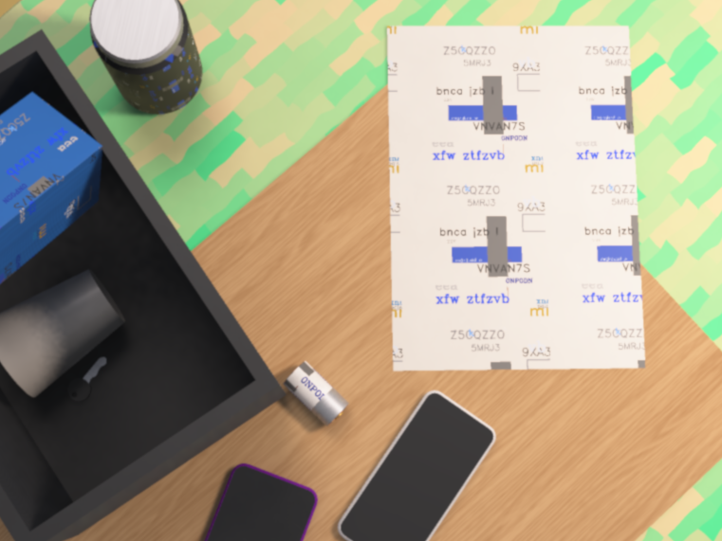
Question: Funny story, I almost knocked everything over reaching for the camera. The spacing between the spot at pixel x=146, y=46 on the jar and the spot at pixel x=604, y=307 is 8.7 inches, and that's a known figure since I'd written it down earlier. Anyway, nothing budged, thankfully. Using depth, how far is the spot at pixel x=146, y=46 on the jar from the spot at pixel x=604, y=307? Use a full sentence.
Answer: Taking depth into account, the spot at pixel x=146, y=46 on the jar and the spot at pixel x=604, y=307 are 8.7 inches apart.

